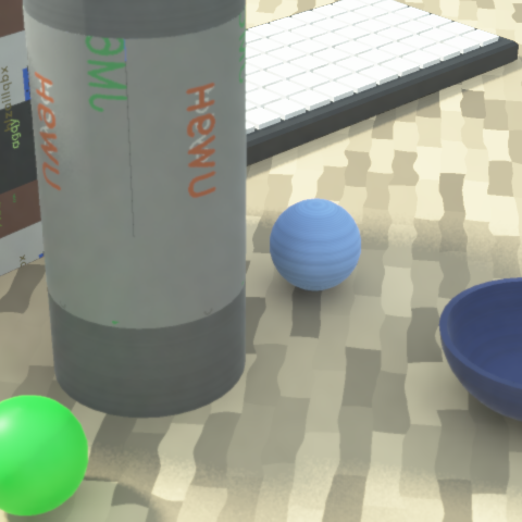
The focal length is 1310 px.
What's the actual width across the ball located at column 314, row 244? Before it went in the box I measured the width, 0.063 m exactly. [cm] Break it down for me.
Actual size ≈ 6.3 cm (from the question)
No estimate is needed, so the answer is 6.3 cm.
